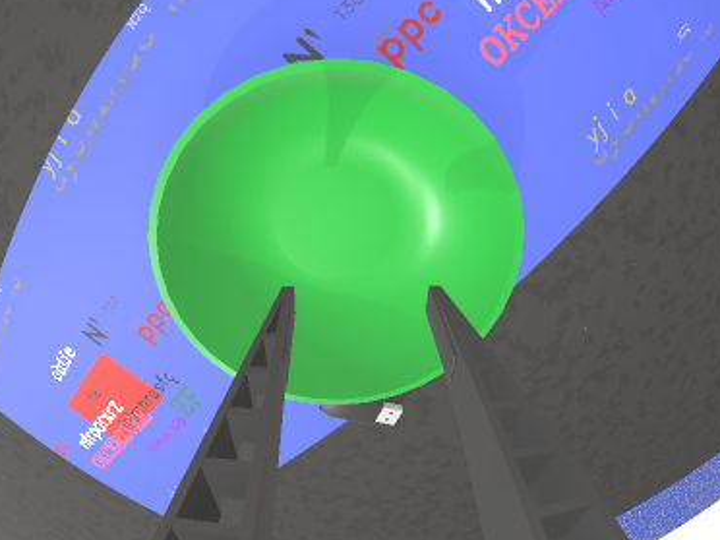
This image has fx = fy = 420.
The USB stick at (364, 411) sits 0.21 m from the camera.
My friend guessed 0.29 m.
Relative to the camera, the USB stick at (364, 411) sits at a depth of 0.21 m.
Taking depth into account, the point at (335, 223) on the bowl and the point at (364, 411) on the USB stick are 0.1 m apart.
